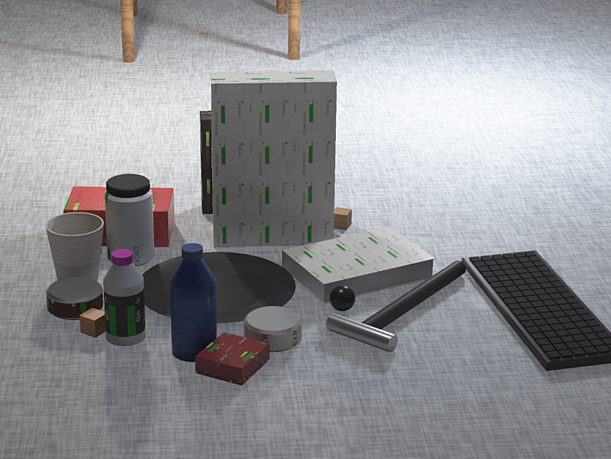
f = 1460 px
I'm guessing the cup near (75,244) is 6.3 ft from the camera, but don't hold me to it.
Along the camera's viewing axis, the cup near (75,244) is 7.4 ft out.
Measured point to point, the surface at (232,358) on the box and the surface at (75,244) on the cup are 1.2 ft apart.
